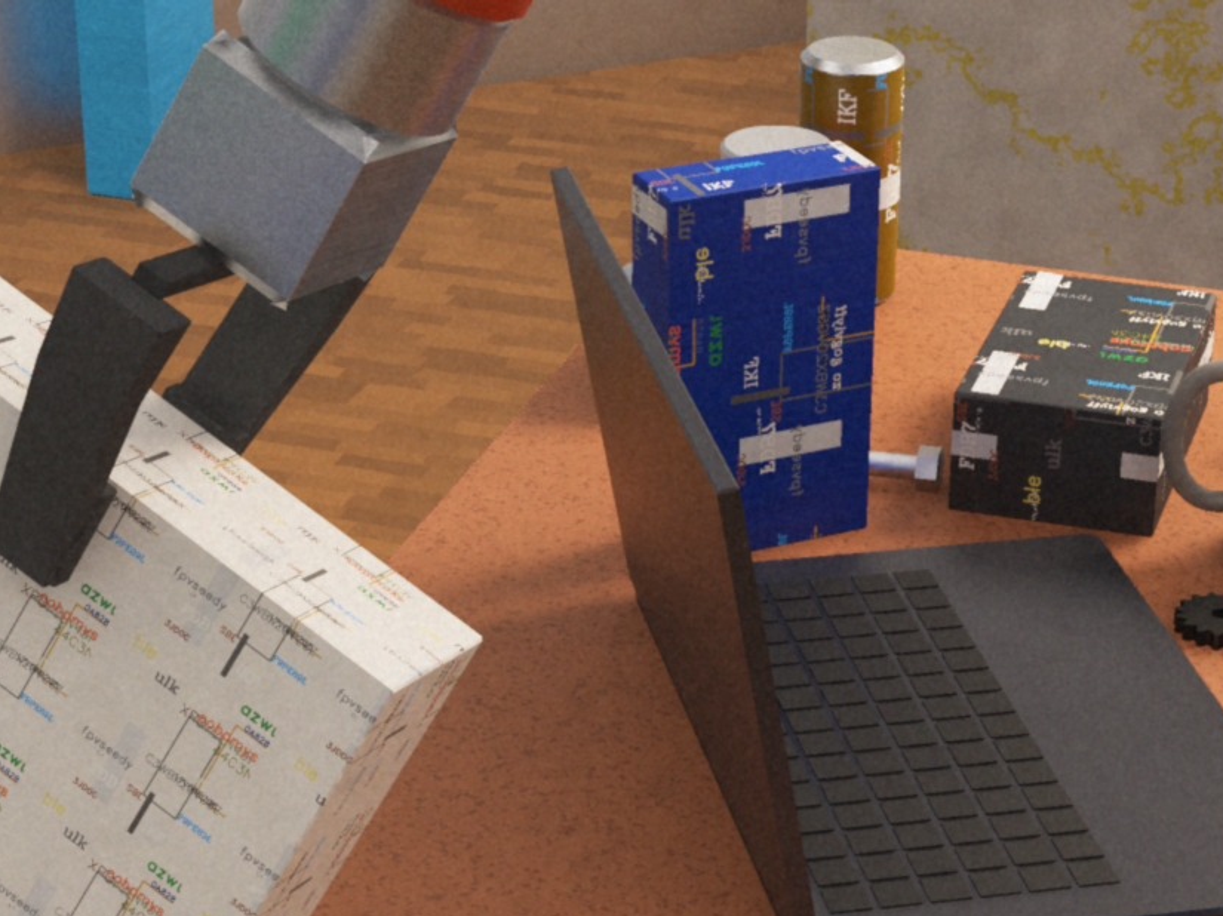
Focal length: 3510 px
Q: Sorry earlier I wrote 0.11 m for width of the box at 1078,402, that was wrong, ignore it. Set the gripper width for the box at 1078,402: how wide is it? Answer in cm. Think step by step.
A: Depth ≈ 158.3 cm
Edge pixels: (960, 384), (1164, 413)
Span in the image = √((1164 - 960)² + (413 - 384)²) = 206 px
True span = depth · span in the image / focal length = 158.3 · 206 / 3510 = 9.3 cm
